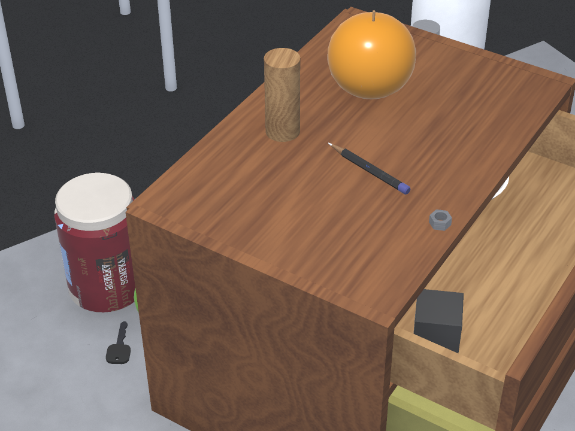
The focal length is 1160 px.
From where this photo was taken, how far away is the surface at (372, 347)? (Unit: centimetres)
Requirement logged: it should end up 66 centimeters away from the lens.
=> roughly 90 centimeters
